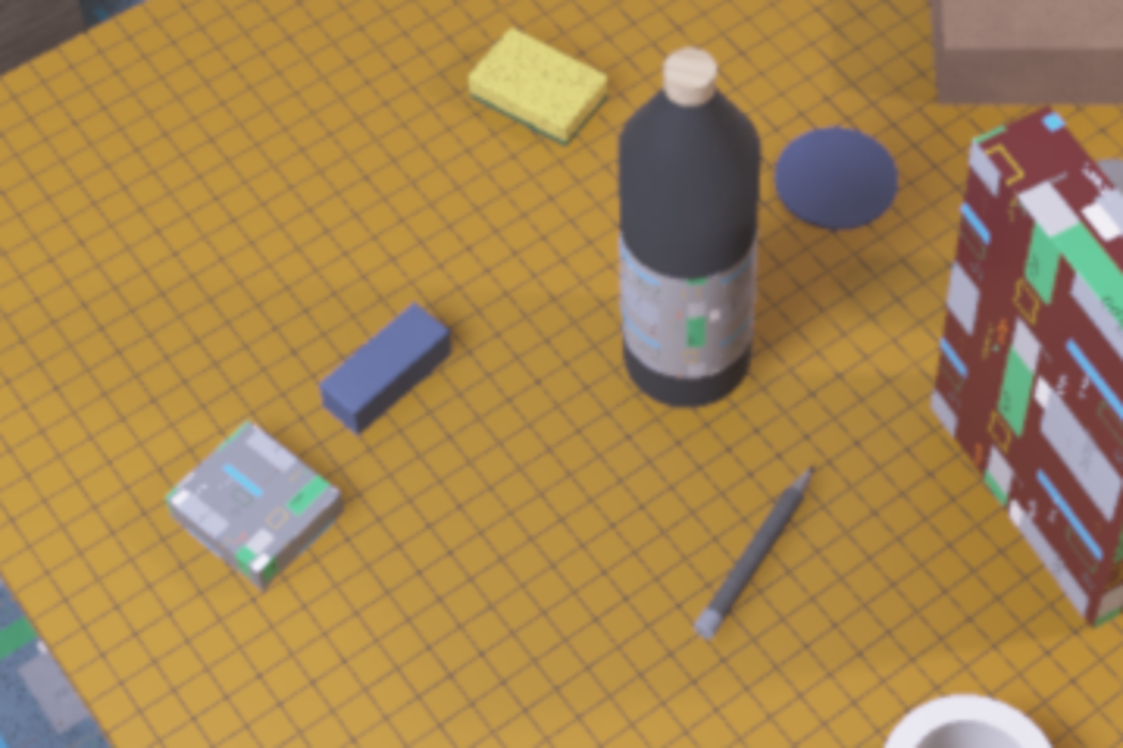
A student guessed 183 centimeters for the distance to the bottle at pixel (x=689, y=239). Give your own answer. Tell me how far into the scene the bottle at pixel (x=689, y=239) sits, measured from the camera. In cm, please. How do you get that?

Physical span ≈ 8.3 cm
Edge pixels: (620, 230), (755, 230)
Span in pixels = 755 − 620 = 135 px
Focal length ≈ 2540 px
Depth = focal length × physical span / span in pixels = 2540 × 8.3 / 135 = 156.2 cm
